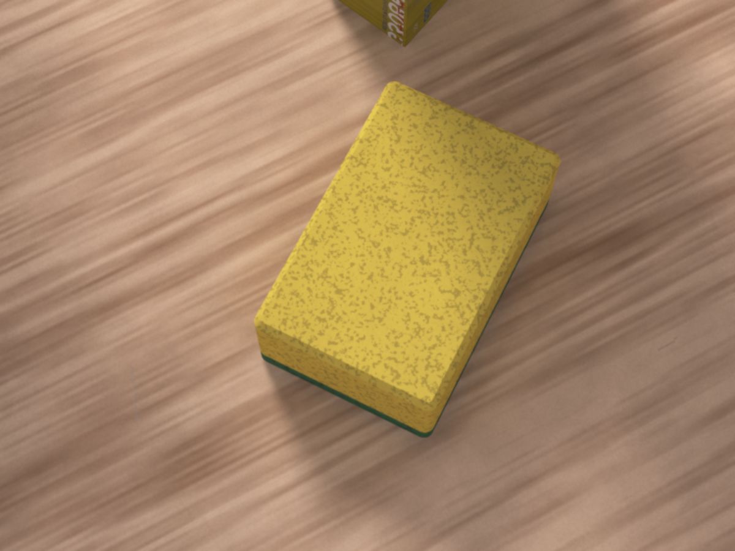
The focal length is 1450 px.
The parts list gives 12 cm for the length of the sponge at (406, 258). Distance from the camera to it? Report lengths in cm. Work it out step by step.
Physical span ≈ 12.0 cm (given)
Endpoints: (334, 394), (474, 116)
Span in the image = √((474 - 334)² + (394 - 116)²) = 311 px
Distance from the camera = focal length × physical span / span in the image = 1450 × 12.0 / 311 = 55.9 cm
